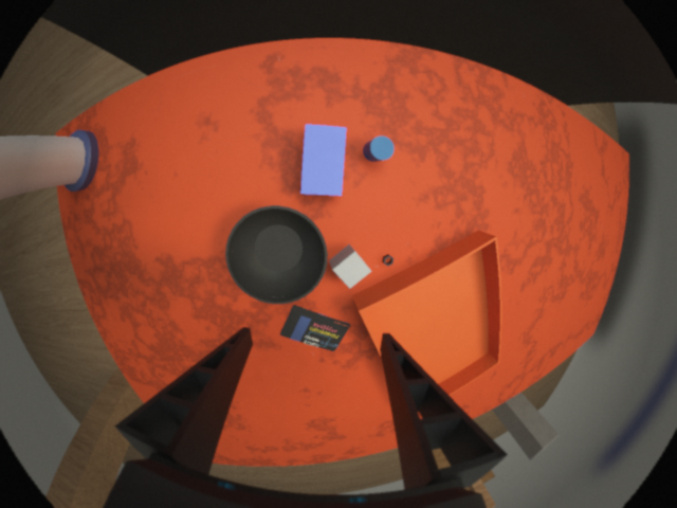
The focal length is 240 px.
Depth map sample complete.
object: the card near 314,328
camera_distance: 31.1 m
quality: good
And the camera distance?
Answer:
That 31.1 m doesn't fit this picture. I'd estimate 31.1 centimetres.
